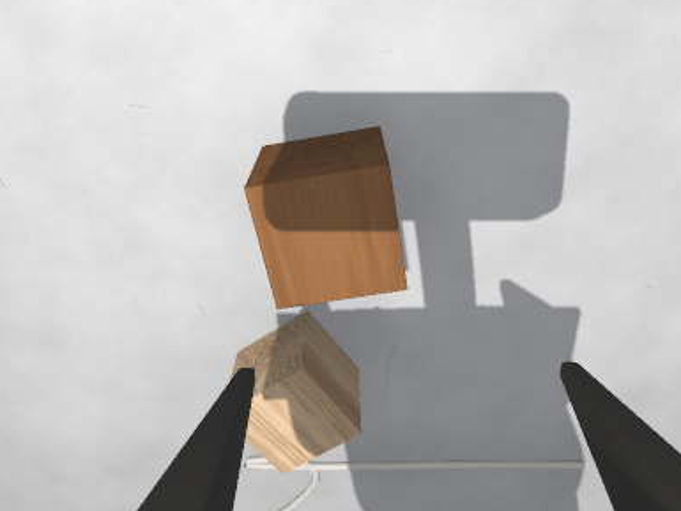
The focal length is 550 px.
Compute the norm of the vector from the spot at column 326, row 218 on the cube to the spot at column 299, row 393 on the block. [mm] 74
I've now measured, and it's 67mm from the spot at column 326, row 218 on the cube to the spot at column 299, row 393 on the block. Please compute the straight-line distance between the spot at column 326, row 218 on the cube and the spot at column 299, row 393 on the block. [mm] 67
